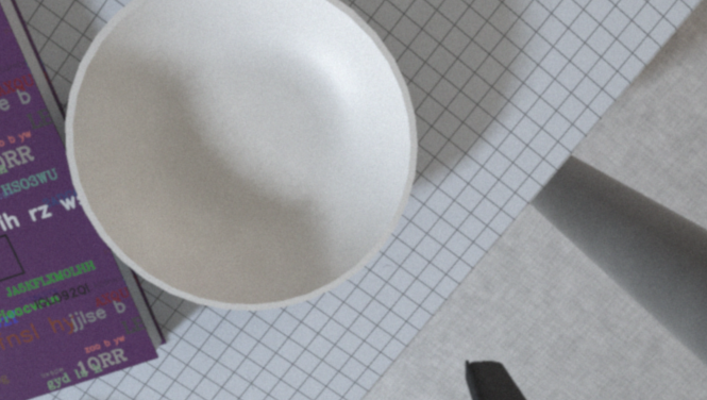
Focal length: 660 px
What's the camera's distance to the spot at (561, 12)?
Around 0.297 m
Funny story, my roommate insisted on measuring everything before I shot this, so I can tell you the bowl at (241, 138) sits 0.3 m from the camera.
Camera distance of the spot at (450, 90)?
Around 0.3 m
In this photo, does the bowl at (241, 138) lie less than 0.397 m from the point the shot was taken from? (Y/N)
Y
